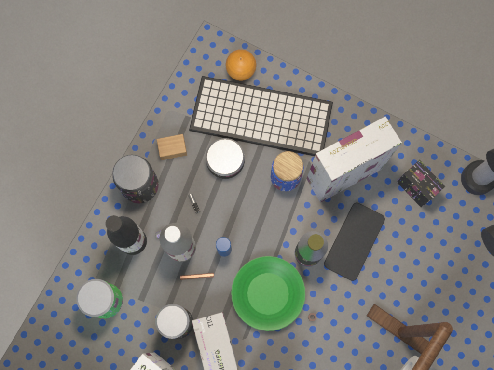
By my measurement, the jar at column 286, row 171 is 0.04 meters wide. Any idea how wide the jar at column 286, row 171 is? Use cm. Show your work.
Real span = 4.0 cm (as stated)
Answer: 4.0 cm
